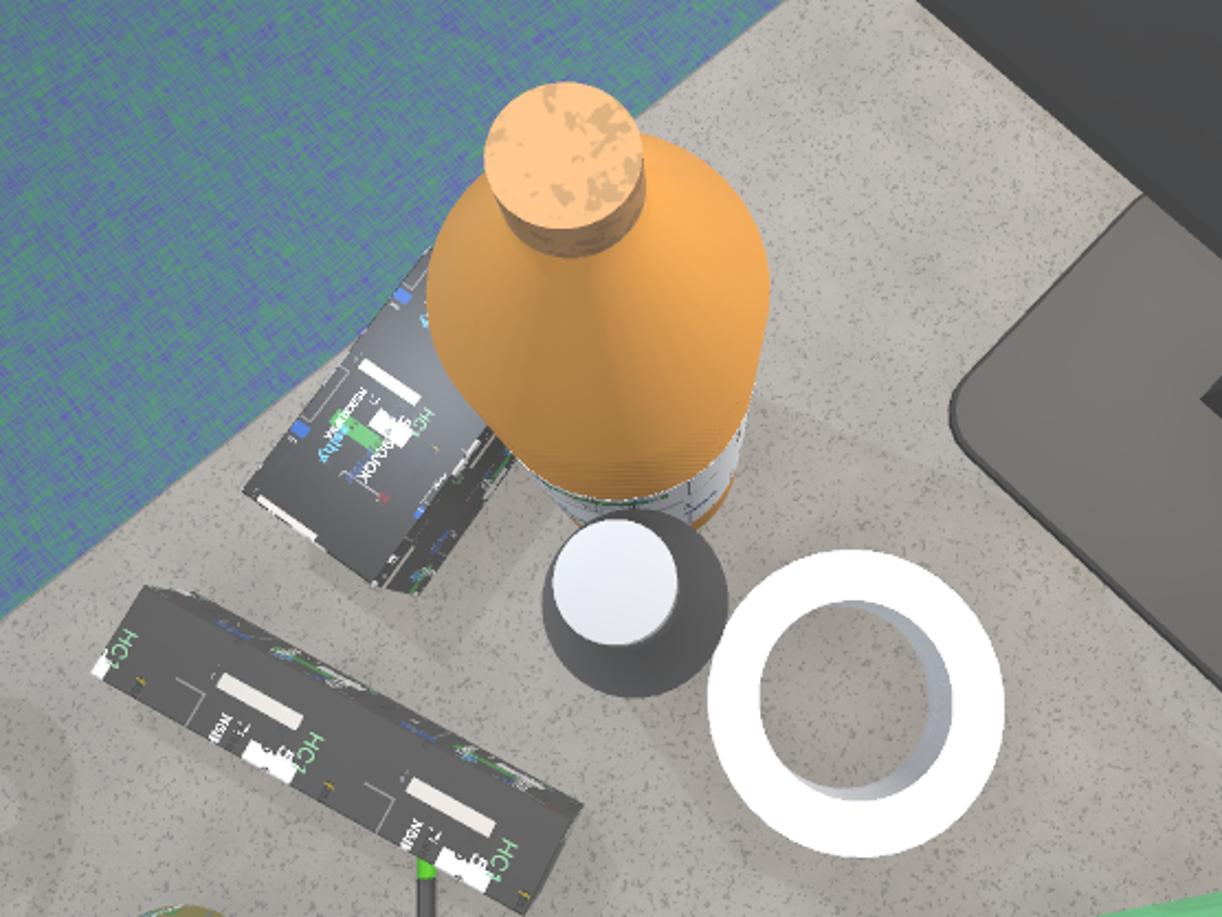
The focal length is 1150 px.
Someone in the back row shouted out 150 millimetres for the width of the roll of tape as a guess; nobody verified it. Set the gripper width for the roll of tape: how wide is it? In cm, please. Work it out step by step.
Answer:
Depth ≈ 44.8 cm
Edge pixels: (708, 703), (1003, 703)
Apparent size = 1003 − 708 = 295 px
Physical size = depth × apparent size / focal length = 44.8 × 295 / 1150 = 11.5 cm
